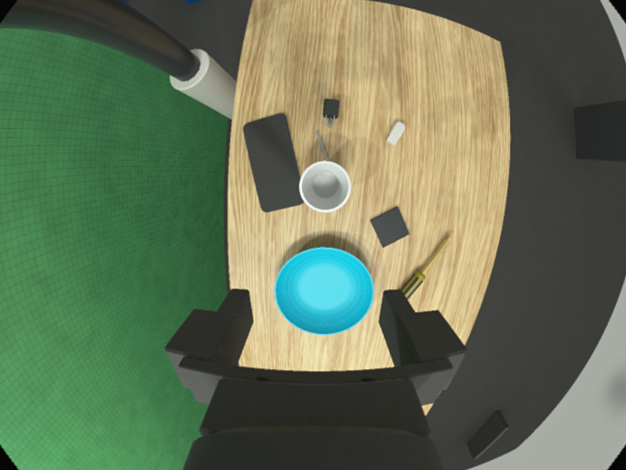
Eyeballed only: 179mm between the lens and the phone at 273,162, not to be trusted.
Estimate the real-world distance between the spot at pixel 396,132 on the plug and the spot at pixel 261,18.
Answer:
Somewhere around 340mm.
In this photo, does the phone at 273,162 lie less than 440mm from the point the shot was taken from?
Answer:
yes
